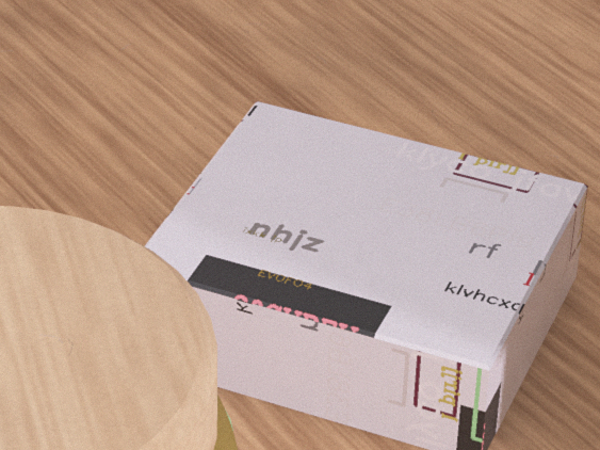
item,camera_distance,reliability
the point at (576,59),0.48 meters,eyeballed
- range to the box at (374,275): 0.485 meters
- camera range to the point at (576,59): 0.608 meters
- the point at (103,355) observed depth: 0.272 meters
